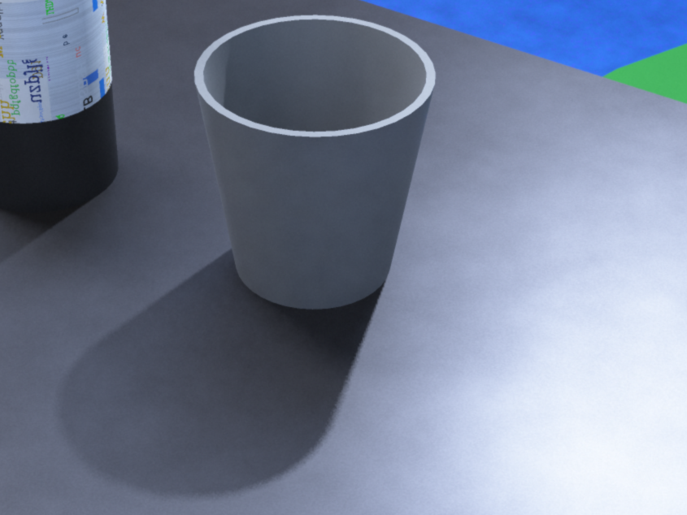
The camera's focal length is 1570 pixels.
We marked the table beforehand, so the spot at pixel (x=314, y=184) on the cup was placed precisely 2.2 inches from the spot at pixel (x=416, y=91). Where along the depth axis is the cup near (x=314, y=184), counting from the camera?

About 19.7 inches

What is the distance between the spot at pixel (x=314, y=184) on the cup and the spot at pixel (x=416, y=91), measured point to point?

2.2 inches

